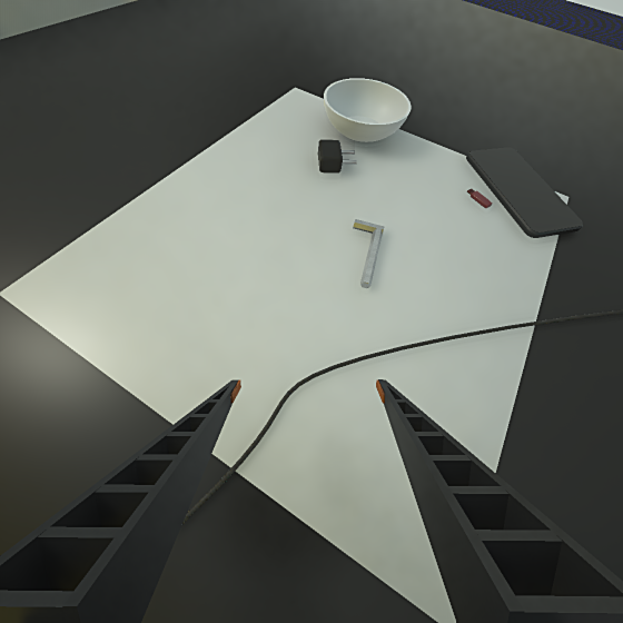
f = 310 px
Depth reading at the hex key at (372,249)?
It's 0.305 m away.
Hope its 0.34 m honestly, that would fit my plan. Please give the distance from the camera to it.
0.305 m or so.
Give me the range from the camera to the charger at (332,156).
I'd say 0.356 m.
